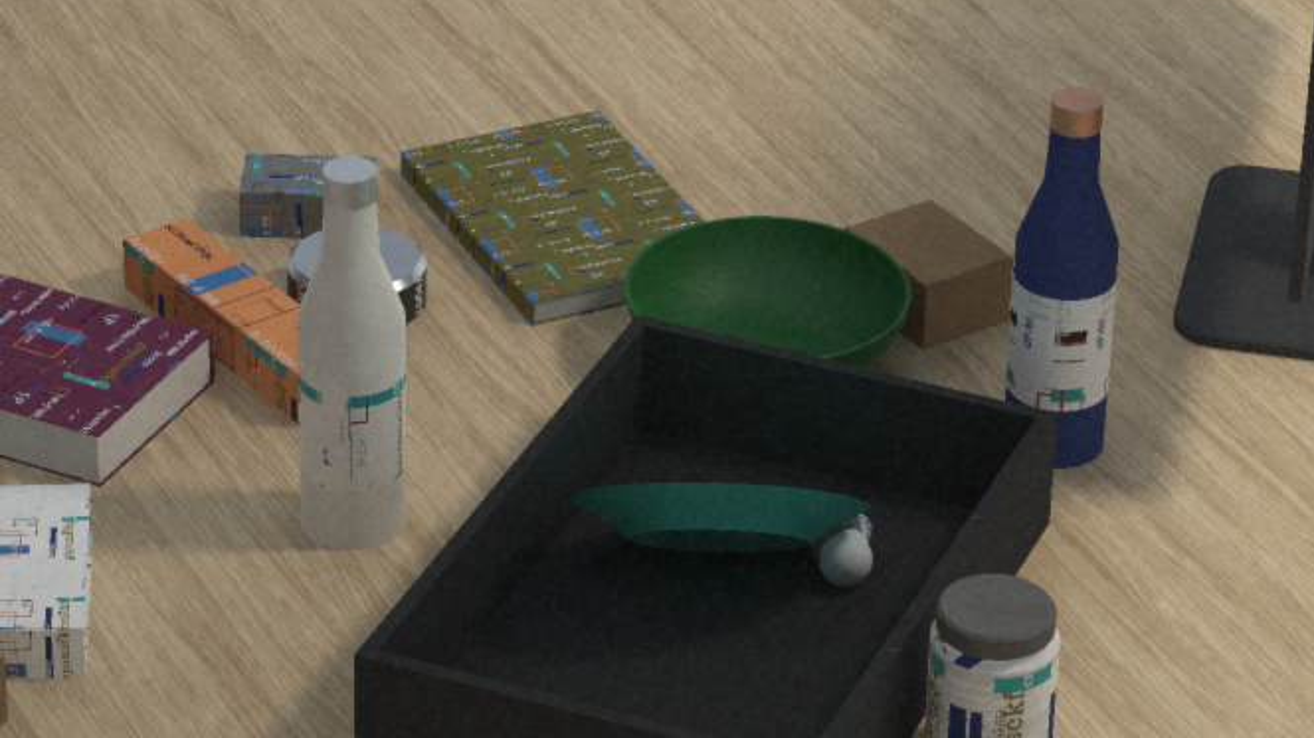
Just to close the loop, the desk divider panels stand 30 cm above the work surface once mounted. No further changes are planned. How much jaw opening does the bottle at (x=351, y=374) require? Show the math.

Distance from the camera ≈ 285.1 cm
Endpoints: (299, 353), (404, 353)
Apparent span = 404 - 299 = 105 px
Focal length ≈ 5120 px
True span = distance from the camera · apparent span / focal length = 285.1 · 105 / 5120 = 5.8 cm
